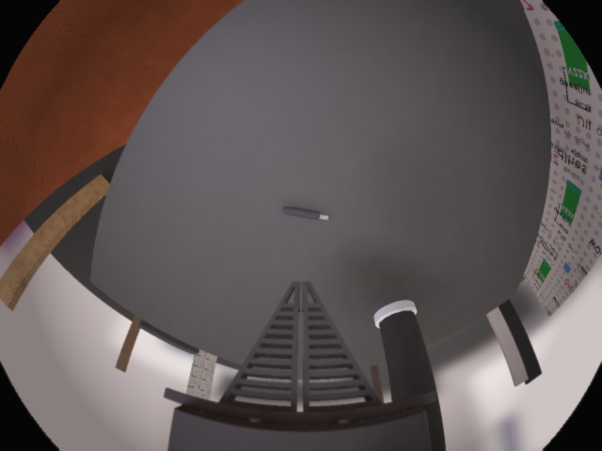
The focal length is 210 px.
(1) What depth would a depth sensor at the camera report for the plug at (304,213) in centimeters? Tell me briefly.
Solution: About 20.9 cm from the camera.
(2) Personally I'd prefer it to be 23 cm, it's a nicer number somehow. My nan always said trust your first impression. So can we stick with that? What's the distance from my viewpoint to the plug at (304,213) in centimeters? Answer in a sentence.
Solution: Its depth is about 20.9 cm.
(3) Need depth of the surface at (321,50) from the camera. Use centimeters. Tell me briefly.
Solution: Looks like 12.2 cm.
